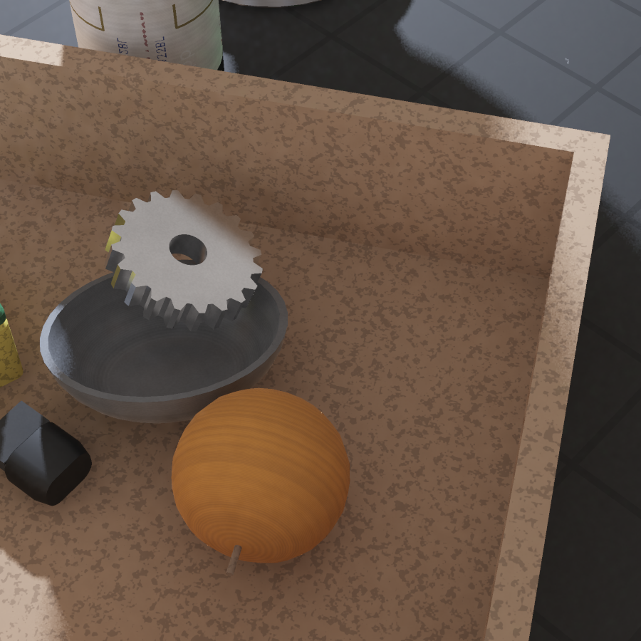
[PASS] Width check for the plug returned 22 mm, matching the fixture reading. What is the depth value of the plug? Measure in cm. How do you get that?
True size ≈ 2.2 cm, as given
Edge pixels: (10, 480), (60, 428)
Apparent size = √((60 - 10)² + (480 - 428)²) = 72 px
Focal length ≈ 1330 px
Distance = focal length × true size / apparent size = 1330 × 2.2 / 72 = 40.6 cm
